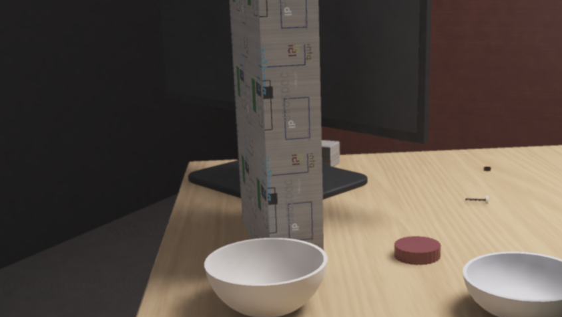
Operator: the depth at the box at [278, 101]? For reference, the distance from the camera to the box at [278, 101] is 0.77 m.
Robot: 0.77 m
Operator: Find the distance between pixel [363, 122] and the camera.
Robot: About 1.036 m
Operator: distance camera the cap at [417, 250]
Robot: About 0.847 m
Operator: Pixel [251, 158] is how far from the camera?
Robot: About 0.884 m
